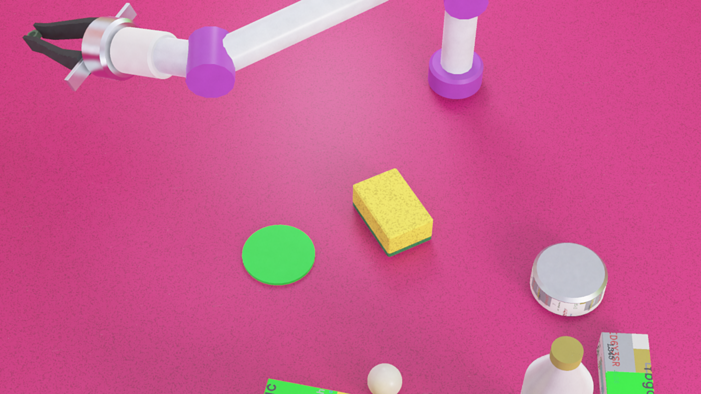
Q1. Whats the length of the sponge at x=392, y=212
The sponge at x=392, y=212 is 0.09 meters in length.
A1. 0.09 meters

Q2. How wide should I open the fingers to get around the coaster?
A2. roughly 0.08 meters

